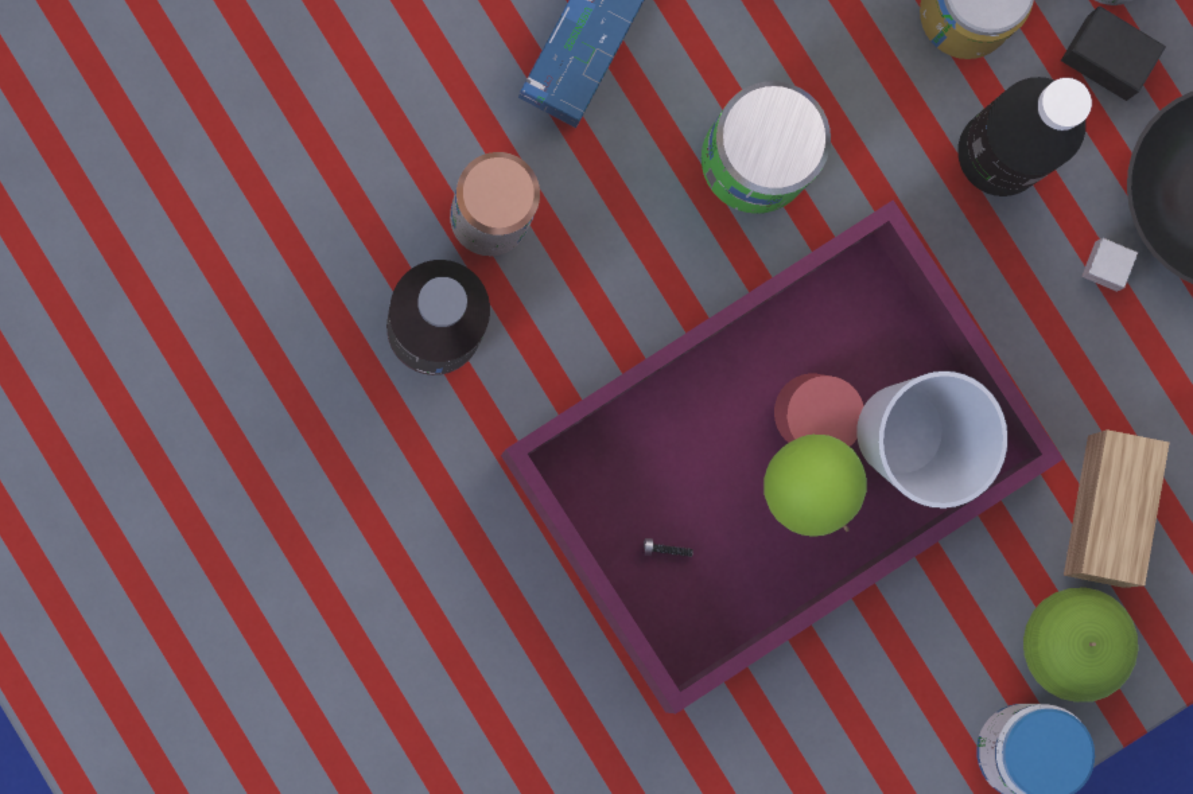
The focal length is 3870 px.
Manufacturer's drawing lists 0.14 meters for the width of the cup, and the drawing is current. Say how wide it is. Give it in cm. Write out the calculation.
True size = 14.0 cm (as stated)
Answer: 14.0 cm
